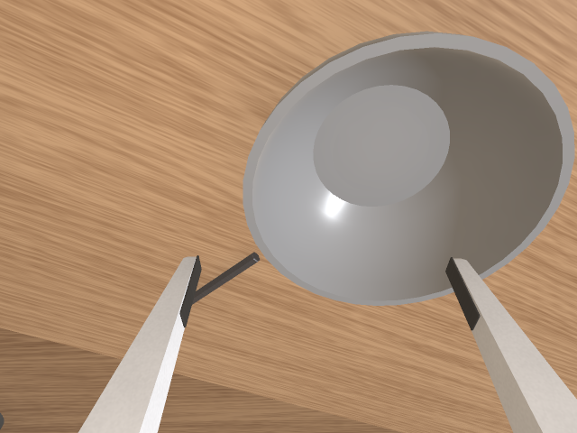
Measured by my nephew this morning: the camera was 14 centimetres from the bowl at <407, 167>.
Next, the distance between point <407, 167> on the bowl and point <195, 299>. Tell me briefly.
12.3 centimetres
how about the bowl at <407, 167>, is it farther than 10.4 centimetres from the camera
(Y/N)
Y
